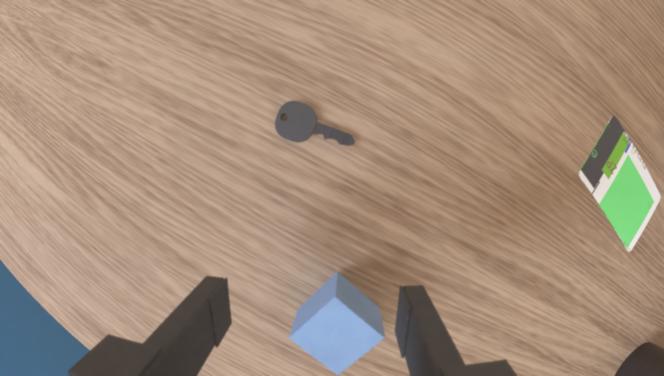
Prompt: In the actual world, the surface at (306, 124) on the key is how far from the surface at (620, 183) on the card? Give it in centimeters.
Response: 21 cm.

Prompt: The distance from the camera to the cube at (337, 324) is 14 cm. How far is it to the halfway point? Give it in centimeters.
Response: 7 cm.

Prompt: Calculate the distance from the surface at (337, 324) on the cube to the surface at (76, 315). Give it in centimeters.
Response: 20.9 cm.

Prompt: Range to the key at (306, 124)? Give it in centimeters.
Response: 16 cm.

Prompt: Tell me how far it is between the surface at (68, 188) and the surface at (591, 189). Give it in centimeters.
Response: 34.2 cm.

